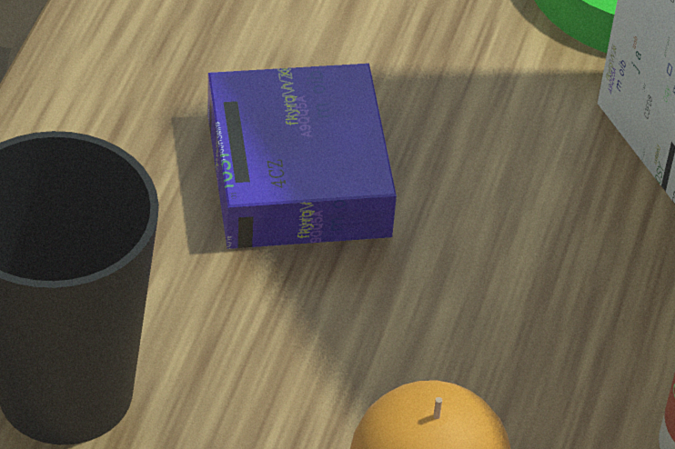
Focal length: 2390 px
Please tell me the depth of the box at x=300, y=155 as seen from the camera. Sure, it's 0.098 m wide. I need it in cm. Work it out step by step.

True size ≈ 9.8 cm (given)
Endpoints: (215, 160), (386, 148)
Size in the image = sqrt((386 - 215)^2 + (160 - 148)^2) = 171 px
Distance from the camera = focal length * true size / size in the image = 2390 * 9.8 / 171 = 137.0 cm
